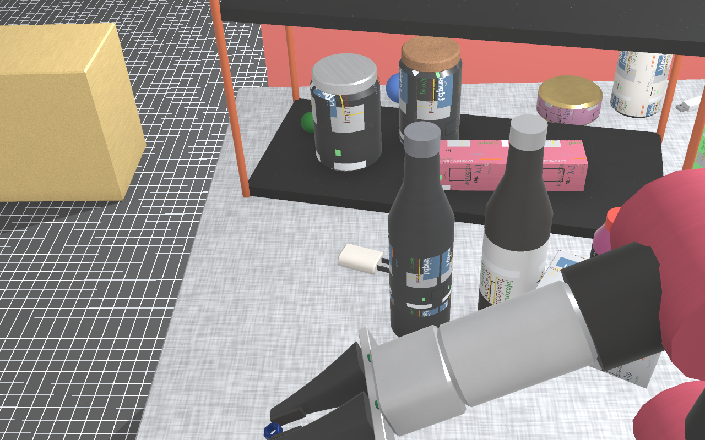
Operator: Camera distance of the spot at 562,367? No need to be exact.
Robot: about 42 centimeters
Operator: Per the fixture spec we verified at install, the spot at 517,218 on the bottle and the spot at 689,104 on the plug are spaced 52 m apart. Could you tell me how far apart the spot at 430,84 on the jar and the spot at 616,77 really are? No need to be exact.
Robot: about 30 centimeters
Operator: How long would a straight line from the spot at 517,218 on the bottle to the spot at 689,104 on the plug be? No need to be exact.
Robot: About 52 centimeters, going by the photo. Is 52 m a typo?
